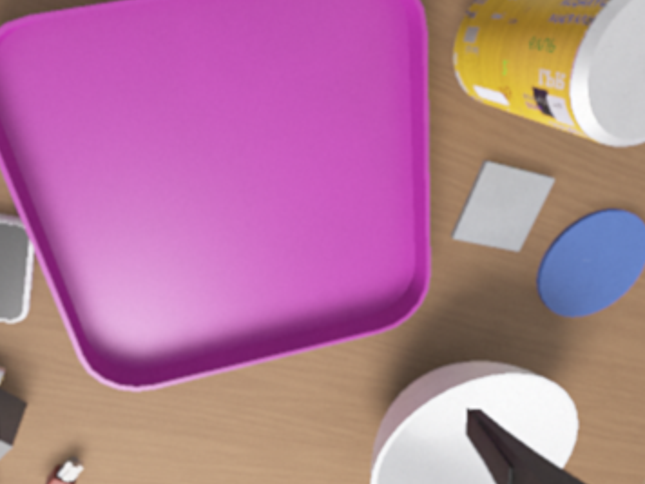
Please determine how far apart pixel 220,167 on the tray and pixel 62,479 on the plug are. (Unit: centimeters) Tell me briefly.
approx 26.7 centimetres

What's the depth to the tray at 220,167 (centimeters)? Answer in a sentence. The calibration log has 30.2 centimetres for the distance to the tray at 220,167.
That's 30.2 centimetres.

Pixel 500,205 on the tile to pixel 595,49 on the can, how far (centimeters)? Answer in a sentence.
It comes to 16.5 centimetres.

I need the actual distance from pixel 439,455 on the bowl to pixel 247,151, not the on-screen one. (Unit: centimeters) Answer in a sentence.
It comes to 33.5 centimetres.

